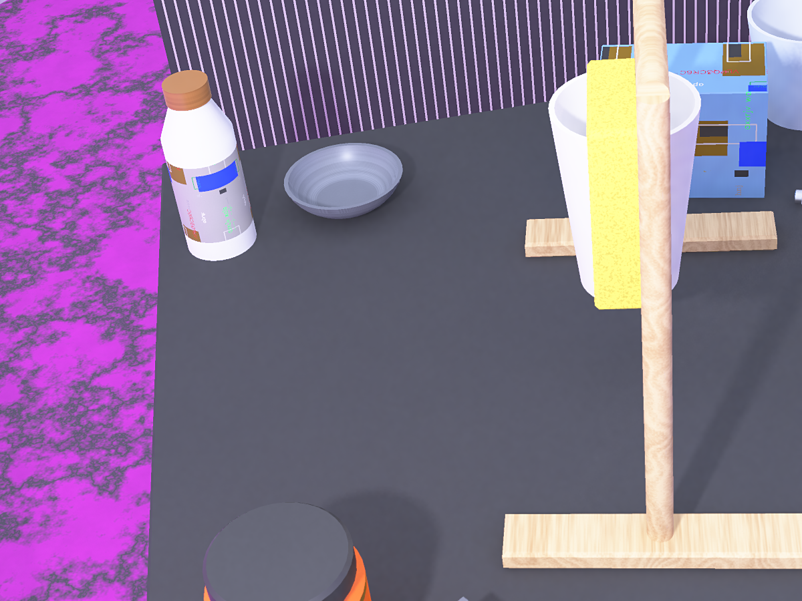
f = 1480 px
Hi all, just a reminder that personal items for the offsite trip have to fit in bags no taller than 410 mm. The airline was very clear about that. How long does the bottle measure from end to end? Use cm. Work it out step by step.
Depth ~ 98.2 cm
Edges: (181, 71), (226, 258)
Size in the image = sqrt((226 - 181)**2 + (258 - 71)**2) = 192 px
Physical size = depth * size in the image / focal length = 98.2 * 192 / 1480 = 12.7 cm
